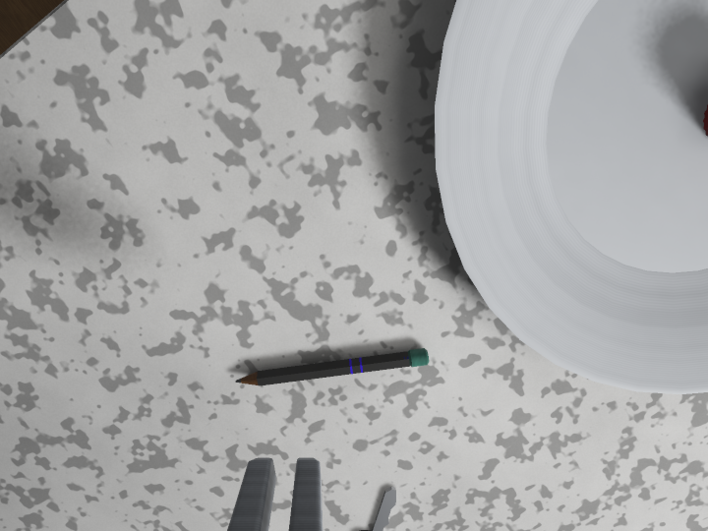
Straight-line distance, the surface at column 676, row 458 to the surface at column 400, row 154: 0.22 m.
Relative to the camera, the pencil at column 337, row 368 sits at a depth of 0.18 m.
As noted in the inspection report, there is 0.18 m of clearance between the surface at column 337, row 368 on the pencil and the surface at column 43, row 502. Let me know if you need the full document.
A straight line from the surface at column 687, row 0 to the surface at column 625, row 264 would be 0.1 m long.
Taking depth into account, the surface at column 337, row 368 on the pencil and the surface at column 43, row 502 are 0.18 m apart.
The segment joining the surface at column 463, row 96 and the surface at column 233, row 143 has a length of 0.09 m.
